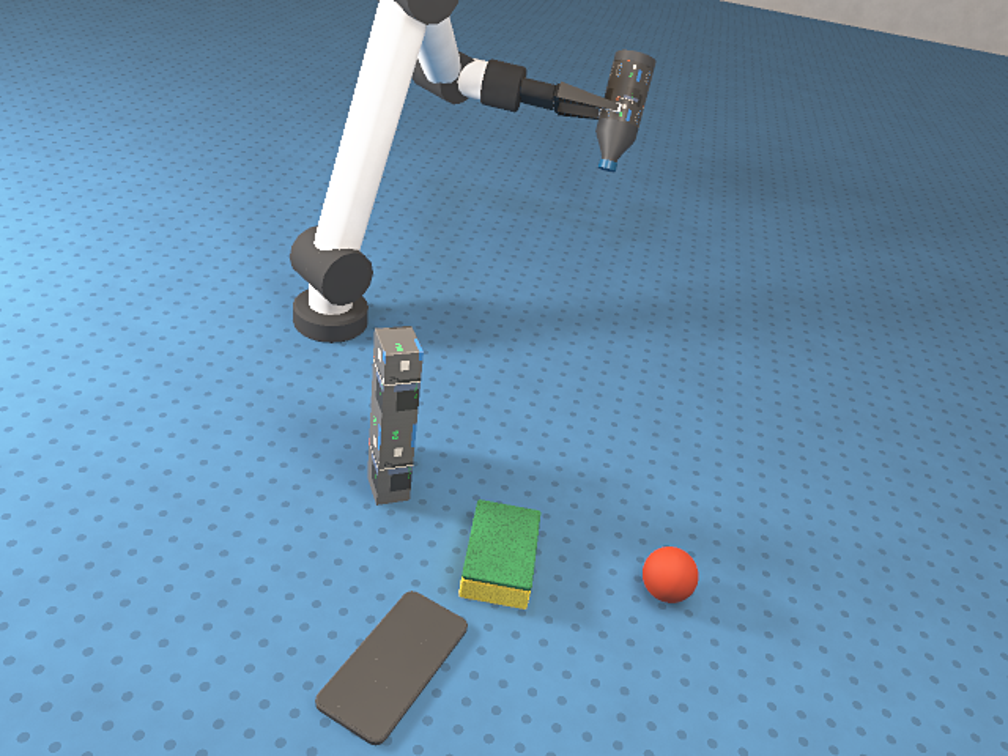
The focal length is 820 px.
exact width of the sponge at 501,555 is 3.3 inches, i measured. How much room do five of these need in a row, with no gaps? 16.5 inches
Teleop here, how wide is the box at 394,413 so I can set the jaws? approximately 2.3 inches
